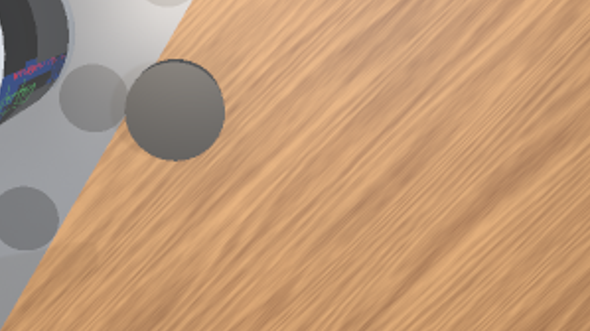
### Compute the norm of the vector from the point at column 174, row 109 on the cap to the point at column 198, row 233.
About 56 mm

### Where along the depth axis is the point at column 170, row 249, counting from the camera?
About 307 mm

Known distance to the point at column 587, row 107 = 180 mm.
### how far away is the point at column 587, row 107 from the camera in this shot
180 mm

